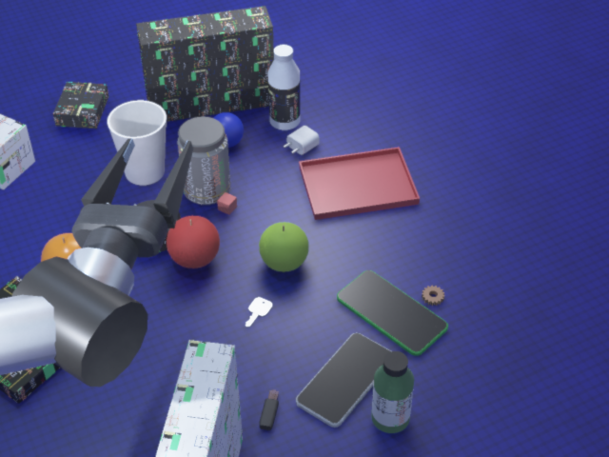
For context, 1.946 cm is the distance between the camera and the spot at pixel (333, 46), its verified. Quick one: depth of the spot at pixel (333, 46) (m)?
1.946 cm can't be right. It looks like about 1.946 meters.
